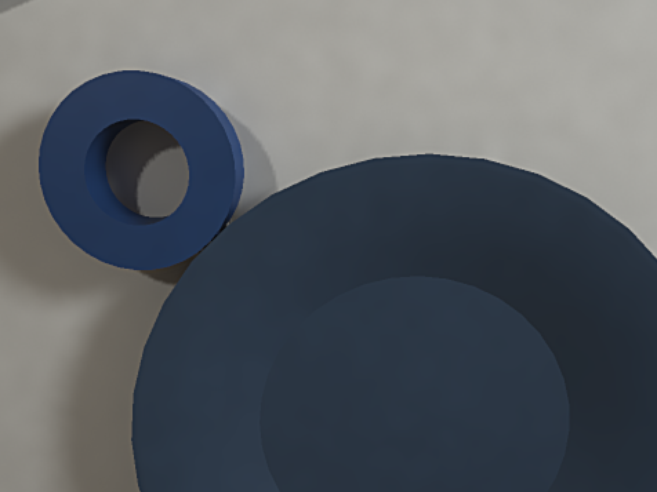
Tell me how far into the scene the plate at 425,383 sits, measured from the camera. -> It's 9 inches away.
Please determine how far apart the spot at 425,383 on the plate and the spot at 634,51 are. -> Roughly 4.9 inches in a straight line.
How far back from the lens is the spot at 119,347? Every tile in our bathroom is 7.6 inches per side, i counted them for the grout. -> I'd estimate 9.1 inches.
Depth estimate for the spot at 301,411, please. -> Estimated at 9.1 inches.
